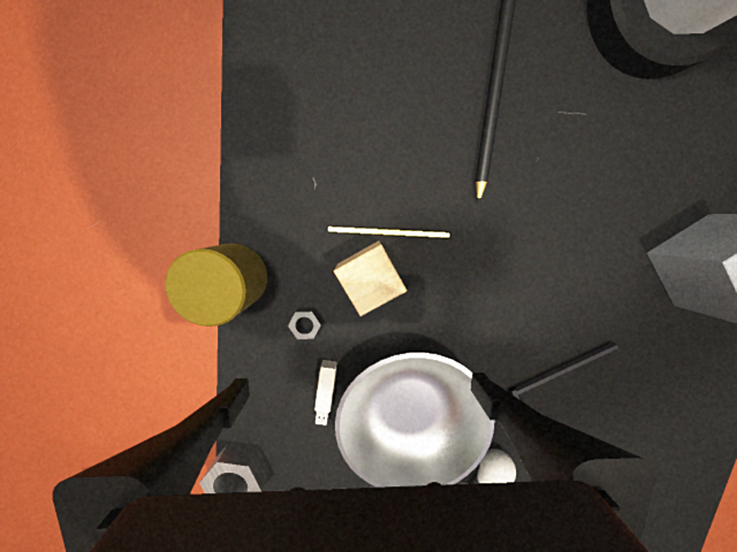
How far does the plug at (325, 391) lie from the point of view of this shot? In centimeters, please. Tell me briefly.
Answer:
Roughly 21.3 cm from the viewpoint.
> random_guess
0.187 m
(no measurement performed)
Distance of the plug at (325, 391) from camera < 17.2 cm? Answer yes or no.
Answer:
no
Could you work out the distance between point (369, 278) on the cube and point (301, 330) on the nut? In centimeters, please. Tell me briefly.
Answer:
My estimate is 6.8 cm.
